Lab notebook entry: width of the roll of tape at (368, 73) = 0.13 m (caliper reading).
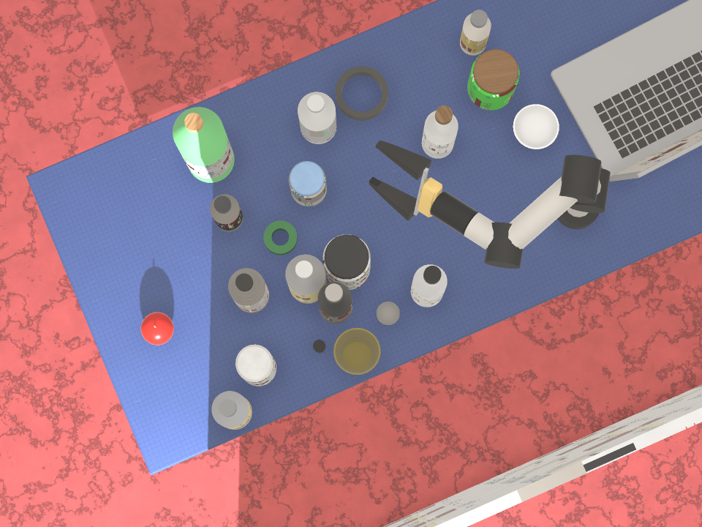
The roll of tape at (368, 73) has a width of 0.13 m.
